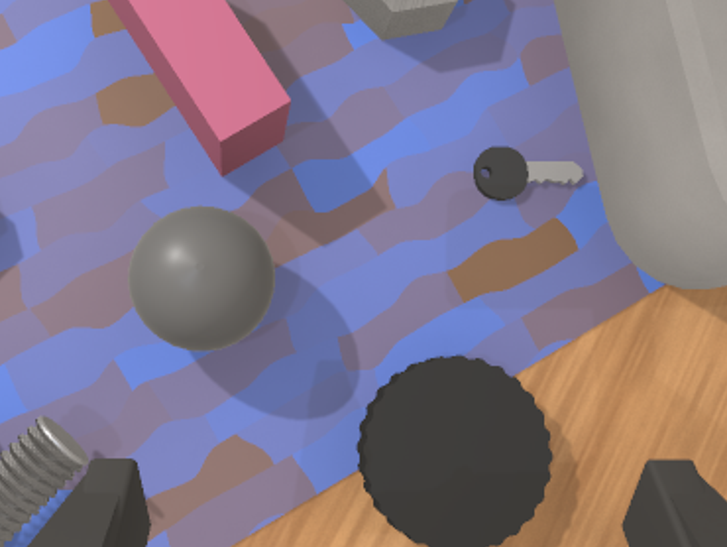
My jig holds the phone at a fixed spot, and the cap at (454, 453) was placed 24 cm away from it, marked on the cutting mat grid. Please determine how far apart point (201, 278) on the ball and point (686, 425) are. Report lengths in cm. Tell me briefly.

Straight line: 17.2 centimeters.

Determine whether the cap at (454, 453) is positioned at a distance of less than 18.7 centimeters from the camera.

no

